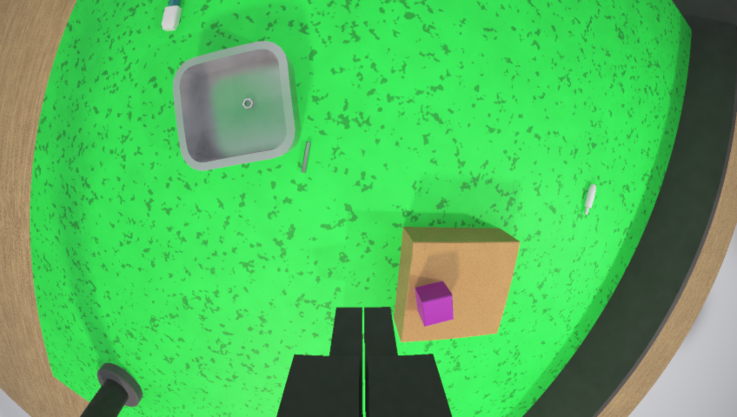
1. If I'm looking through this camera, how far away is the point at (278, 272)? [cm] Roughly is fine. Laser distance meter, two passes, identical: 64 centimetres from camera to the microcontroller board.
33
